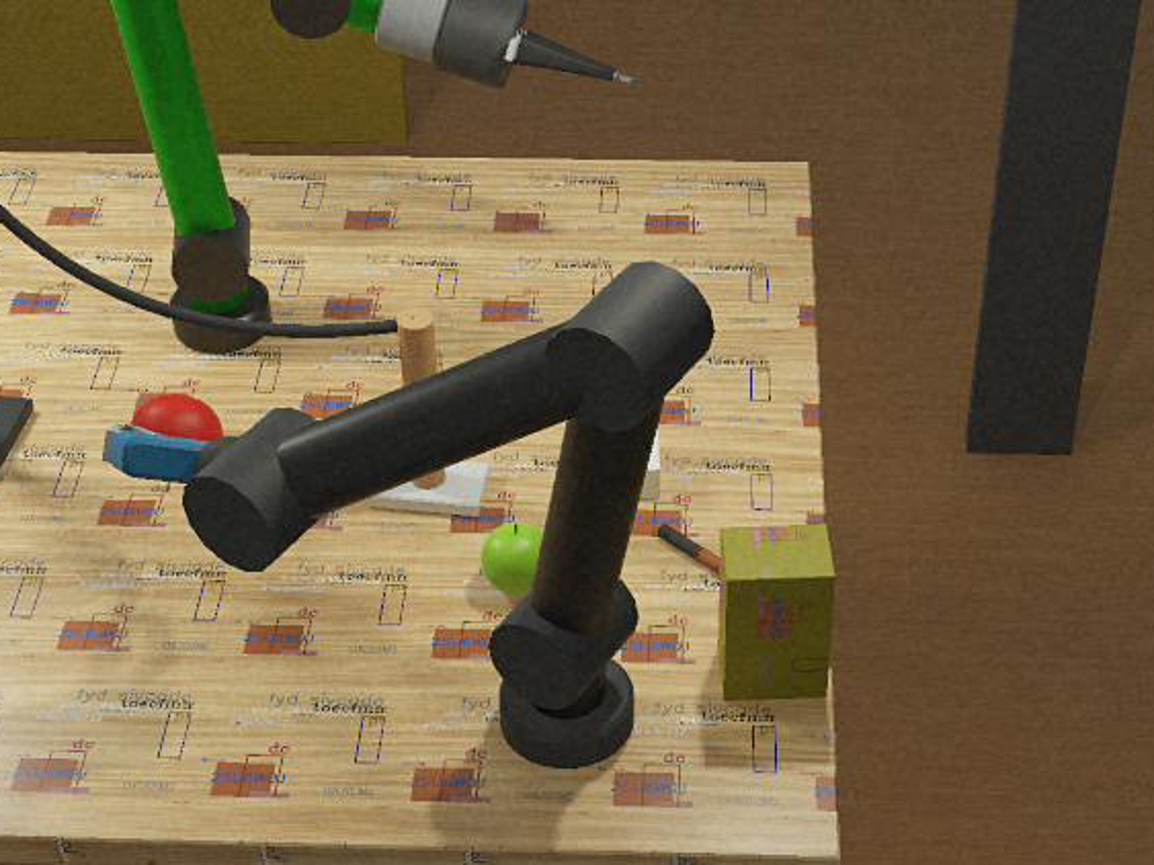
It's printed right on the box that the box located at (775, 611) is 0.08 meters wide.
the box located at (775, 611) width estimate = 0.08 meters
